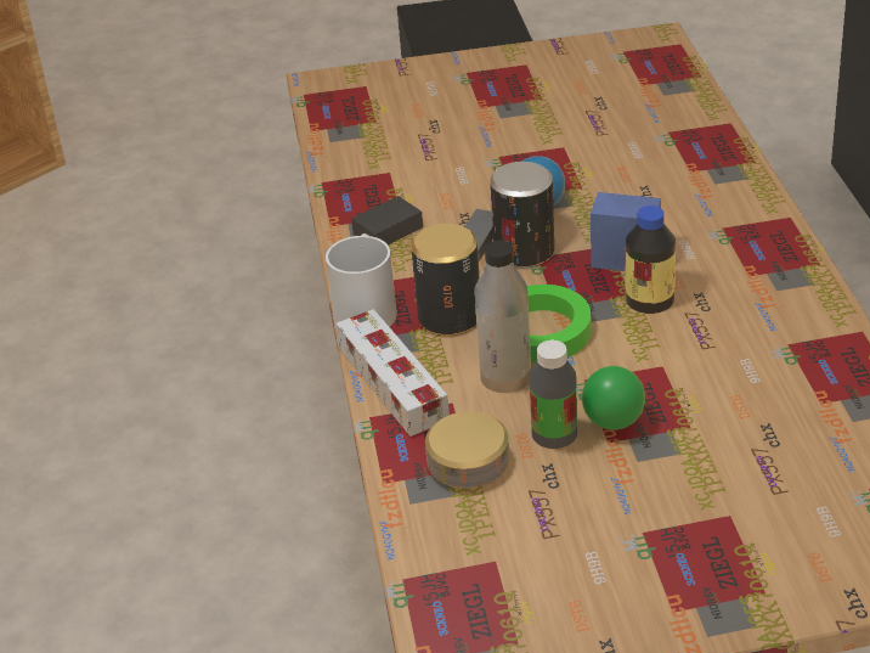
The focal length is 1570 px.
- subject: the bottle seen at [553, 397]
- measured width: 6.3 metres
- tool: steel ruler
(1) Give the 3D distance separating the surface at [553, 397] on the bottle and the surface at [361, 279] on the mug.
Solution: 0.29 metres
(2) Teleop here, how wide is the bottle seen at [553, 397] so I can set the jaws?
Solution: It looks closer to 0.05 metres, so I'd double-check that 6.3 metres.
